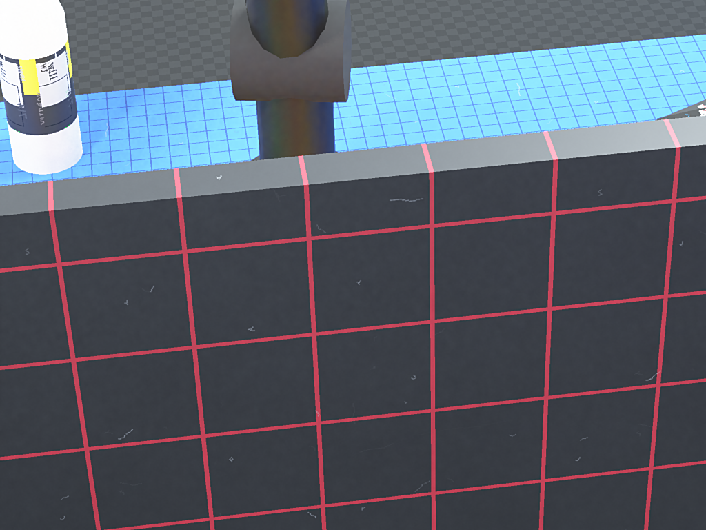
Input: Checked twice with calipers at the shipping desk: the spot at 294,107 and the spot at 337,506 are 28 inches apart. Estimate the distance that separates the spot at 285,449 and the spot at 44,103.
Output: Straight line: 34.3 inches.
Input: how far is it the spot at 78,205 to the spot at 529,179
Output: Straight line: 7 inches.
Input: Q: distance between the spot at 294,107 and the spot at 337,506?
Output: 28 inches, as you mentioned.
